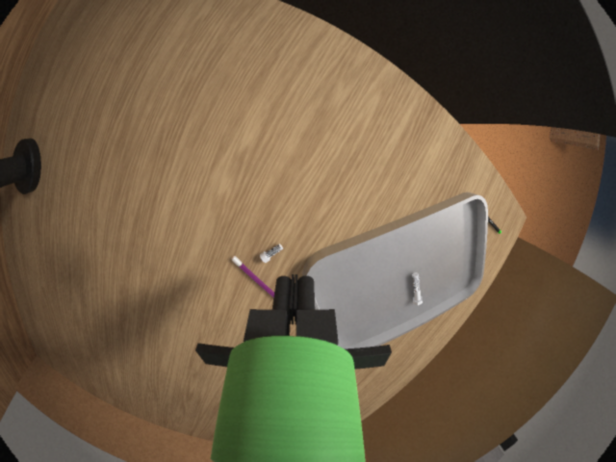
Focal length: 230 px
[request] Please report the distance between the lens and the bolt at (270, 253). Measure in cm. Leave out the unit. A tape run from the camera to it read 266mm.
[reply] 26.6
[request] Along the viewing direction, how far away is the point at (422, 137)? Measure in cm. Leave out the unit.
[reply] 25.6
